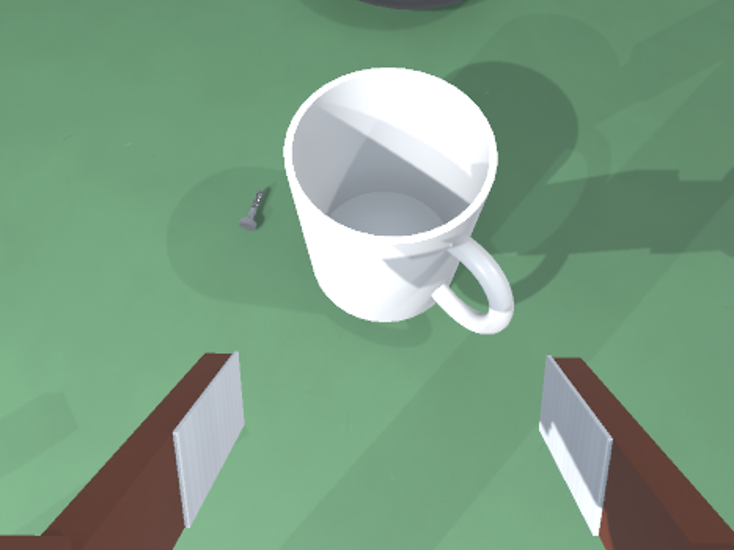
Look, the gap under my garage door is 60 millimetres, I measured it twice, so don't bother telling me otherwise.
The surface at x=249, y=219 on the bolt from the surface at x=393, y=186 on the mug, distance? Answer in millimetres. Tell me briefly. About 86 millimetres apart.
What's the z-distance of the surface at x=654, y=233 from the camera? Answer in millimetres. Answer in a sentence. It's 281 millimetres away.
